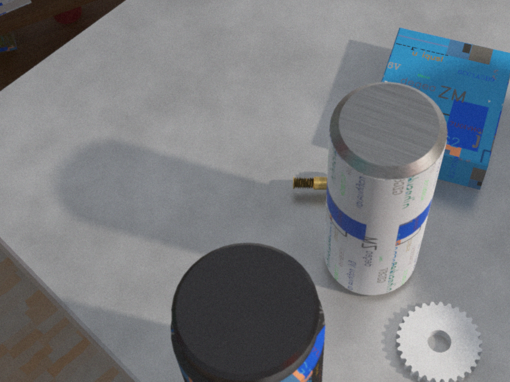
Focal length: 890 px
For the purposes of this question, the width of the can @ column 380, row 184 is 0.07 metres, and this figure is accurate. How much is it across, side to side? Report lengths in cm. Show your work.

Actual size ≈ 7.0 cm (as stated)
There's nothing to calculate: the width is 7.0 cm.
